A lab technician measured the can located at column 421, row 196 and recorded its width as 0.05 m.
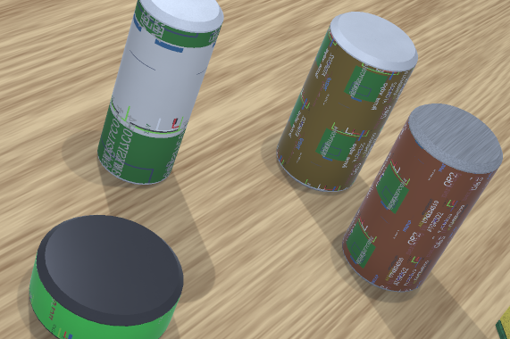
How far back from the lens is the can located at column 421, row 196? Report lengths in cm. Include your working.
True size = 5.0 cm (from the question)
Edges: (377, 175), (463, 222)
Apparent size = √((463 − 377)² + (222 − 175)²) = 98 px
Focal length ≈ 930 px
Distance = focal length × true size ÷ apparent size = 930 × 5.0 ÷ 98 = 47.4 cm
